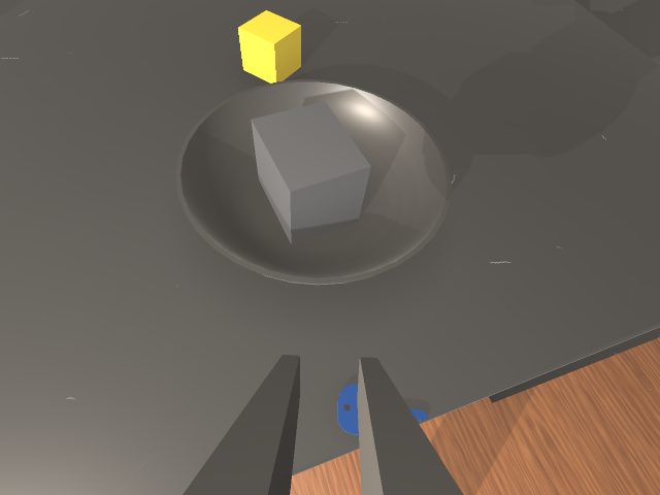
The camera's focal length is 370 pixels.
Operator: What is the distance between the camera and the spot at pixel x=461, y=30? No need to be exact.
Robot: Roughly 44 centimeters from the viewpoint.
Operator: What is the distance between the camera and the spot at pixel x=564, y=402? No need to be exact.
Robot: 107 centimeters.
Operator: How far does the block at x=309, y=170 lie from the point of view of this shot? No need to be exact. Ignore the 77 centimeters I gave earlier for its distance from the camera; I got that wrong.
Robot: 22 centimeters.
